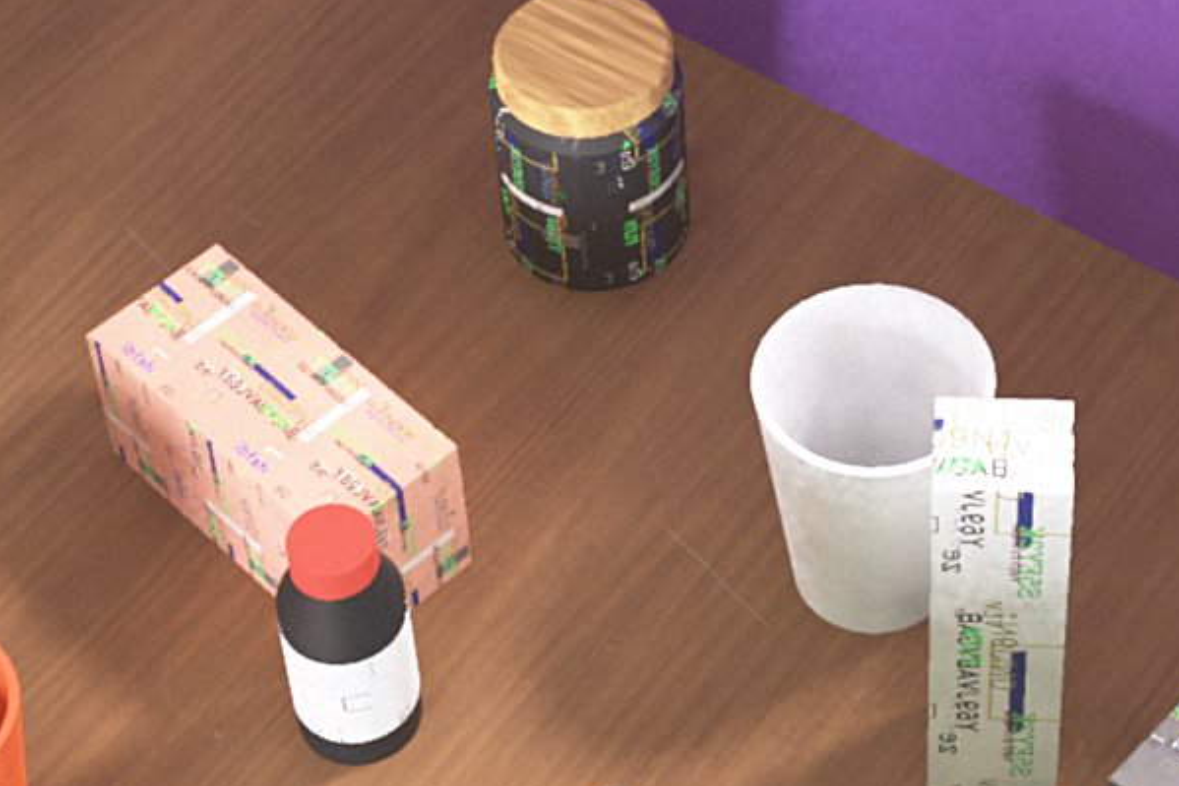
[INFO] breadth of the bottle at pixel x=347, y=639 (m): 0.04
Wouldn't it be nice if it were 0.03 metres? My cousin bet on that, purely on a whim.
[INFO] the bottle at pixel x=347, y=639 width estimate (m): 0.04
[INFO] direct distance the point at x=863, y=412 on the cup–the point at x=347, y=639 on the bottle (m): 0.21
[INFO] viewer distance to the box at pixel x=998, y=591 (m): 1.25
